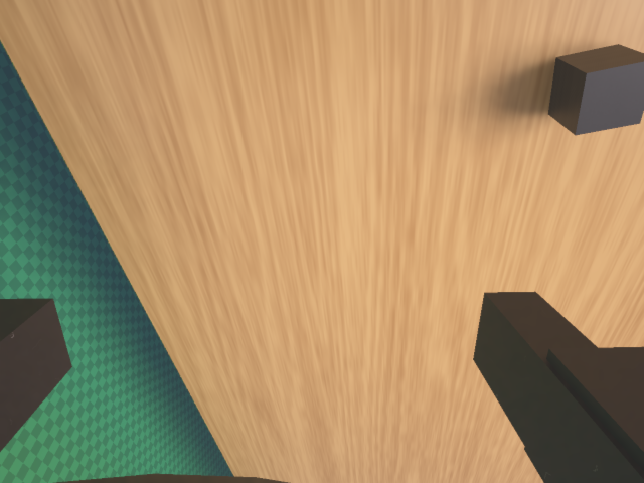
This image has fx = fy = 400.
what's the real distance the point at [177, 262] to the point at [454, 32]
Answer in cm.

21.1 cm

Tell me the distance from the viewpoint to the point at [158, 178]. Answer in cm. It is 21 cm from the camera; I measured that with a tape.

21 cm

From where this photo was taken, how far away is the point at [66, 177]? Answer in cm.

34.4 cm

